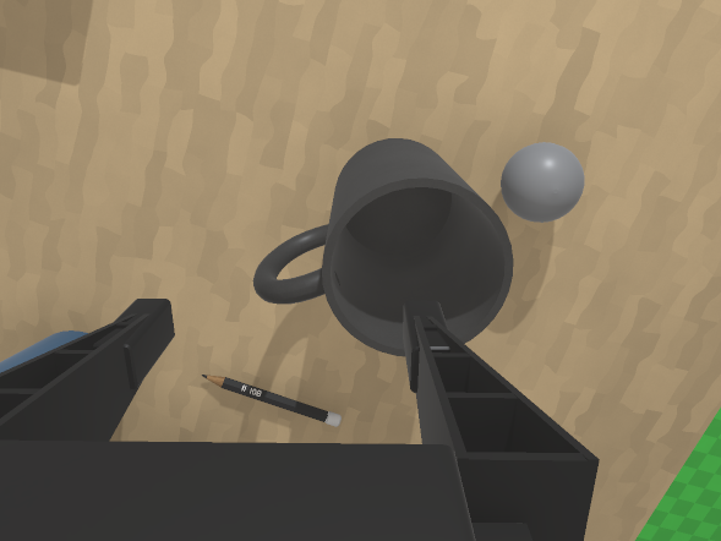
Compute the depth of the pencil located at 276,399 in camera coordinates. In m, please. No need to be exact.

0.32

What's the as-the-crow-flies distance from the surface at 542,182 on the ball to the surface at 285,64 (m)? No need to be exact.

0.14

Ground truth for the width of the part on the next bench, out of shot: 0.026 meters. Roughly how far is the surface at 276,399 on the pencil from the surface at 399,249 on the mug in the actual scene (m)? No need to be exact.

0.12

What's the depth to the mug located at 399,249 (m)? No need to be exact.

0.29

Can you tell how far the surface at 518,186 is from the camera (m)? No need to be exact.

0.25

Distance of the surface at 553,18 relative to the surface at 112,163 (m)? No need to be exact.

0.24

